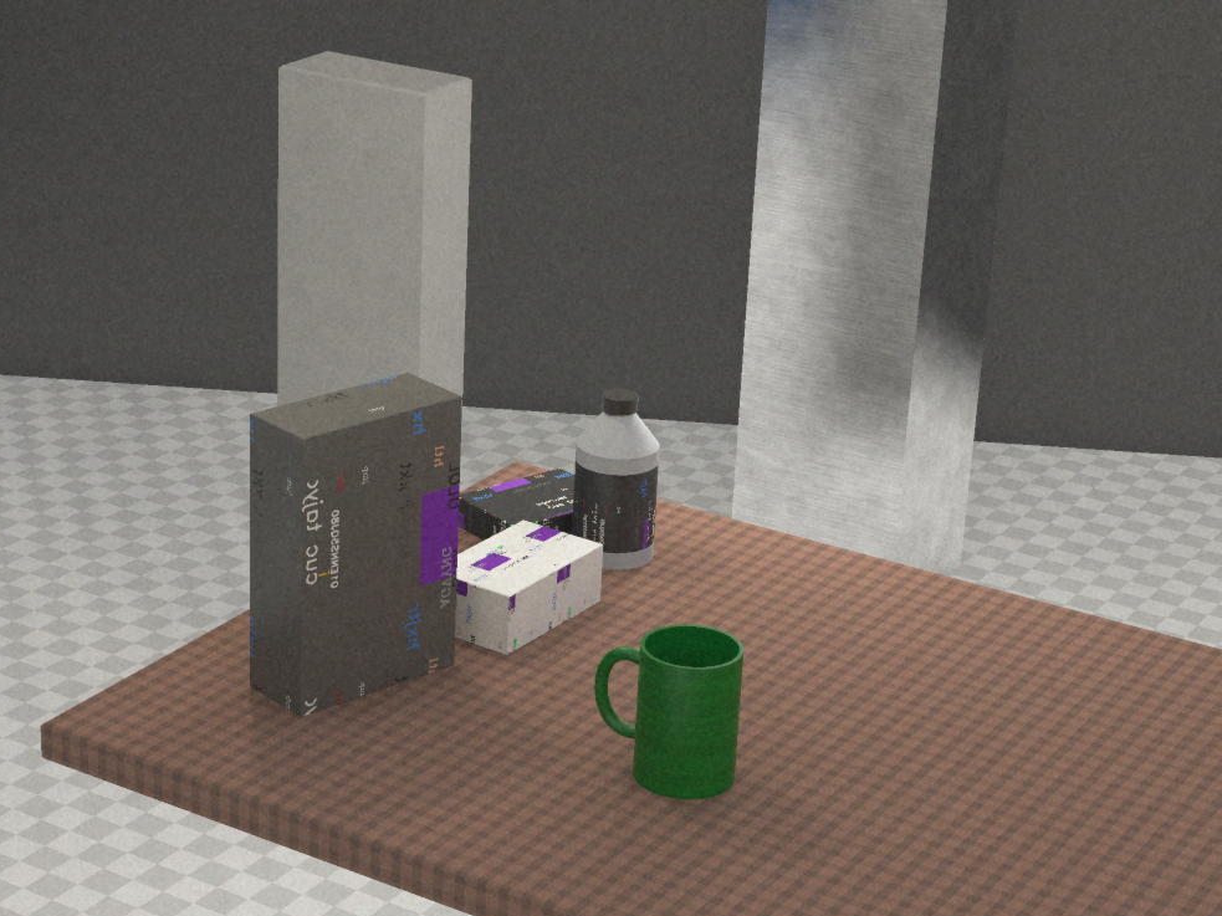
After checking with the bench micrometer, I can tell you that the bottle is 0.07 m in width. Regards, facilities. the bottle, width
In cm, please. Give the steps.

Physical size = 7.0 cm (as stated)
Answer: 7.0 cm
